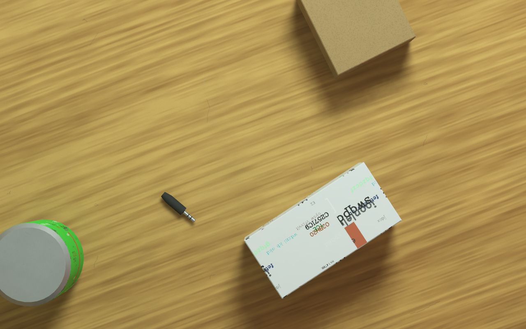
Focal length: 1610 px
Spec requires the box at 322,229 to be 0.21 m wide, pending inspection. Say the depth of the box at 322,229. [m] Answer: 1.45 m
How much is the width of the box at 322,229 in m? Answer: 0.06 m
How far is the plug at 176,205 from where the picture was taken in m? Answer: 1.52 m
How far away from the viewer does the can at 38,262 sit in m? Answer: 1.42 m
